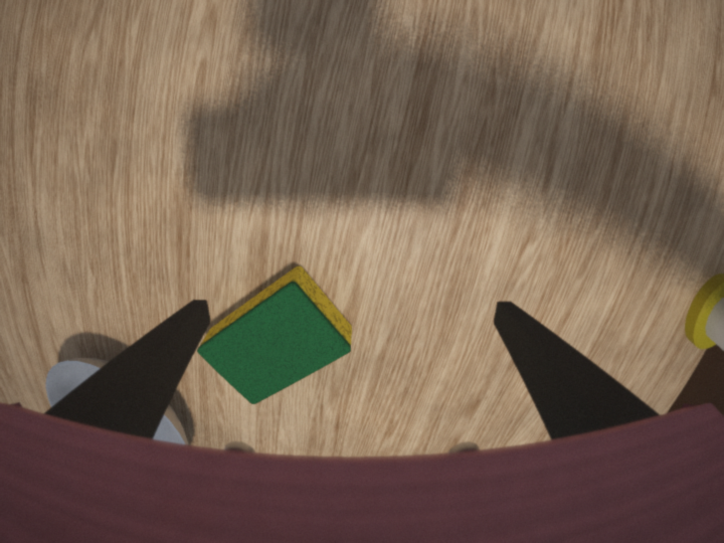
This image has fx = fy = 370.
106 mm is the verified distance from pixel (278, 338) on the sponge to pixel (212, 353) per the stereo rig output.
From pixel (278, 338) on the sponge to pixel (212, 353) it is 106 mm.
